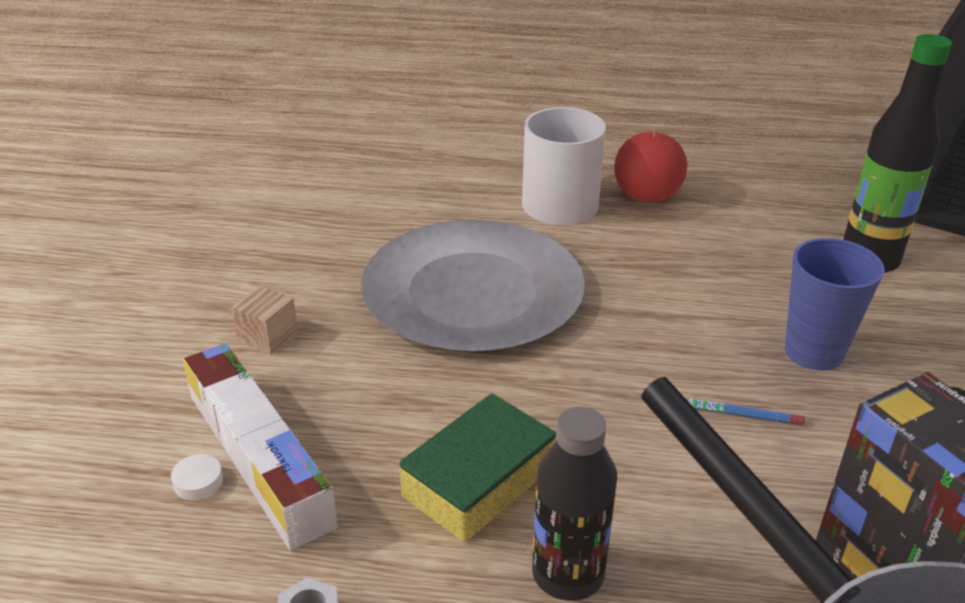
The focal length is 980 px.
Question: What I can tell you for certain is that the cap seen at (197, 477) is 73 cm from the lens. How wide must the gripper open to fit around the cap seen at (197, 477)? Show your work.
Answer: Depth: about 73.0 cm (given)
Edges: (172, 483), (221, 471)
Size in the image = sqrt((221 - 172)^2 + (483 - 471)^2) = 50 px
Physical size = depth * size in the image / focal length = 73.0 * 50 / 980 = 3.7 cm
